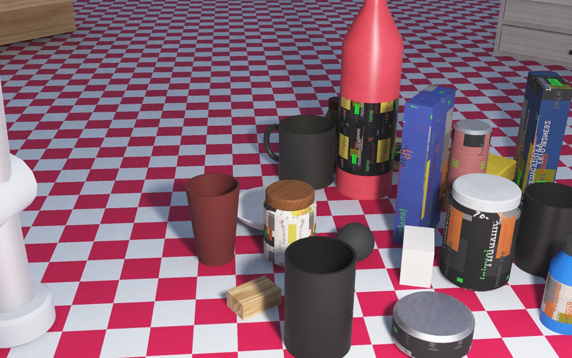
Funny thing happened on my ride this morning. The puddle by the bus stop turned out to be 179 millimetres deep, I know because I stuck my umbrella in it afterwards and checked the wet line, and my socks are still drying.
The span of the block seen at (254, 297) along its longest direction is 60 millimetres.
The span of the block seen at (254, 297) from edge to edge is 39 millimetres.
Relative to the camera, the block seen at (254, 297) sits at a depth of 728 millimetres.
